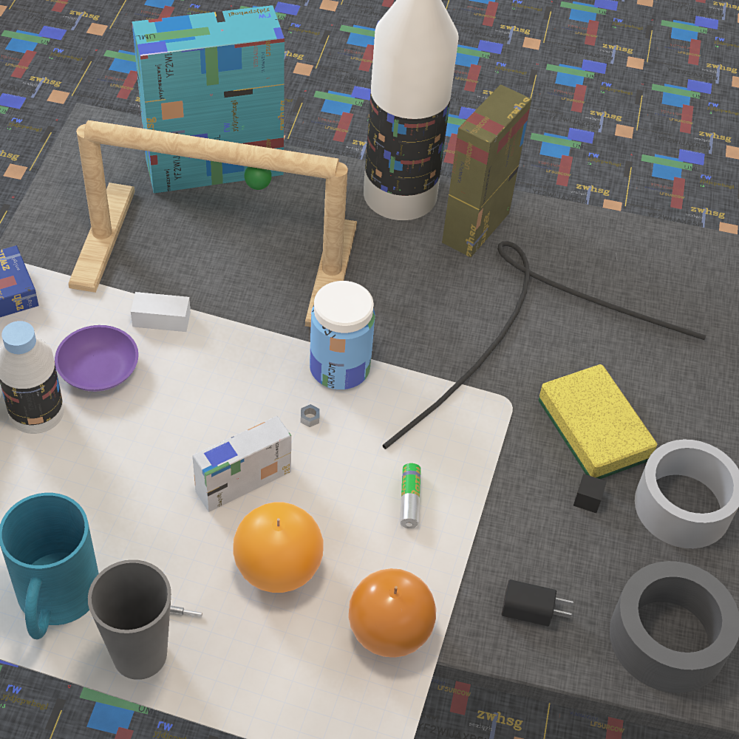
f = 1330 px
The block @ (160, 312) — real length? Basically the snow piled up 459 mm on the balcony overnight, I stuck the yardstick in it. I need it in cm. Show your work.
Depth ≈ 141.3 cm
Endpoints: (131, 309), (189, 314)
Size in the image = √((189 − 131)² + (314 − 309)²) = 58 px
Physical size = depth × size in the image / focal length = 141.3 × 58 / 1330 = 6.2 cm
